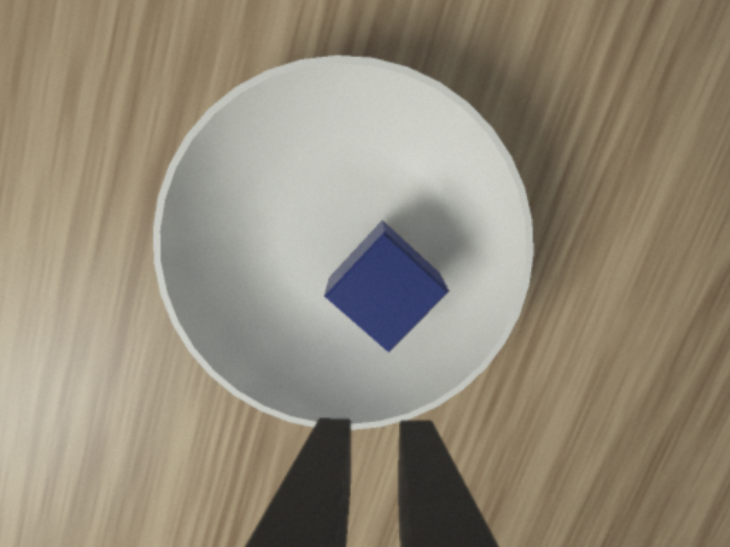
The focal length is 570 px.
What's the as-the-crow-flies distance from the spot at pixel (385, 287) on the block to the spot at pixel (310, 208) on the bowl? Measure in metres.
0.062 m.
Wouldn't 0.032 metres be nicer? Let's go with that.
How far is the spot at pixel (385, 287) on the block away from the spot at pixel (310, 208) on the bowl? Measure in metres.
0.062 m.
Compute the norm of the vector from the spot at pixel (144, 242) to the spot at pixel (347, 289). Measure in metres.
0.114 m.
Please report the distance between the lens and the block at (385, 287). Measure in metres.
0.249 m.
